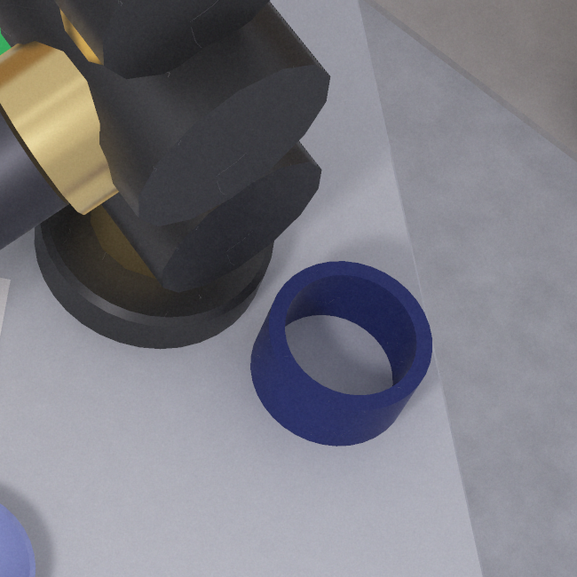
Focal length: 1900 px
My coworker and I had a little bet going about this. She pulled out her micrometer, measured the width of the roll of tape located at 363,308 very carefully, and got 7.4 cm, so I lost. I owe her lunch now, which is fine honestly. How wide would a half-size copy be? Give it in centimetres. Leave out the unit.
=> 3.7
